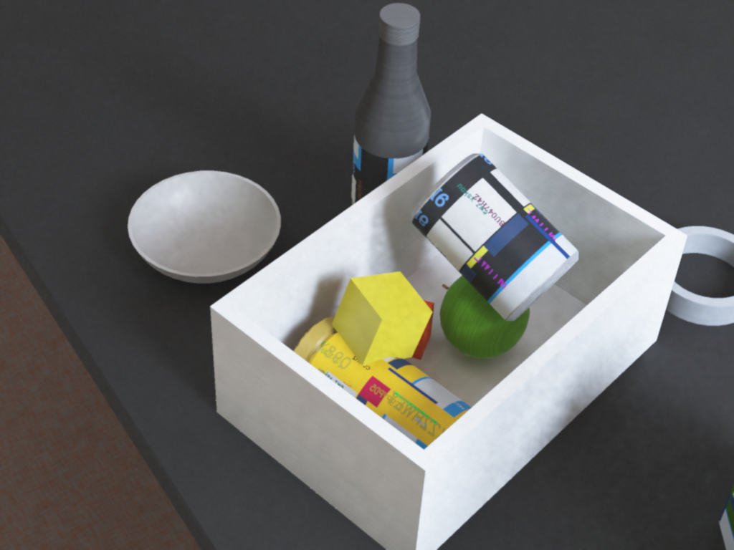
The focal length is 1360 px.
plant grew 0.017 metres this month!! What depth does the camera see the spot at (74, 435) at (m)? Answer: 2.034
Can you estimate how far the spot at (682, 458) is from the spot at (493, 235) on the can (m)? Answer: 0.228
